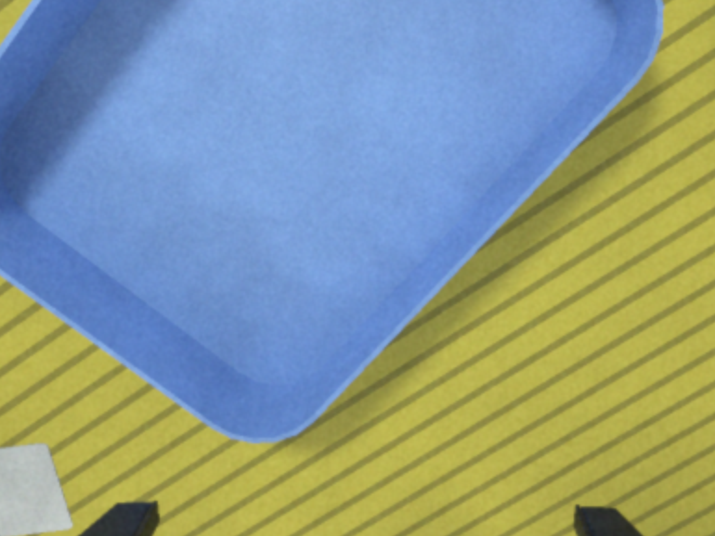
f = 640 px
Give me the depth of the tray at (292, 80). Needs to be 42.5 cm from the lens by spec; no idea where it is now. 28.5 cm
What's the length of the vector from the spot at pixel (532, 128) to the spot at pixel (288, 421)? 17.4 cm
